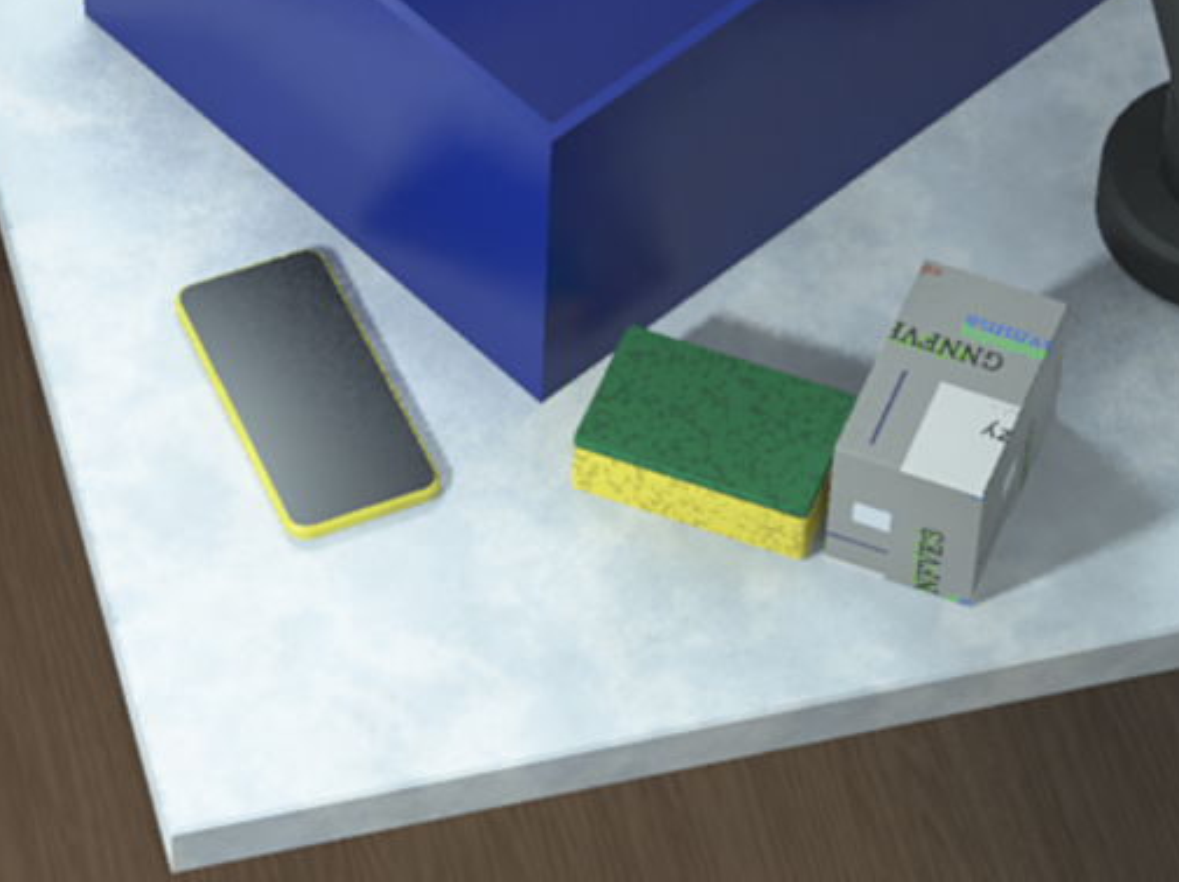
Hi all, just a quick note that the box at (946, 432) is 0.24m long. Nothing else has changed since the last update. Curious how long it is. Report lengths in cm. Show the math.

True size = 24.0 cm (your figure)
No estimate is needed, so the answer is 24.0 cm.
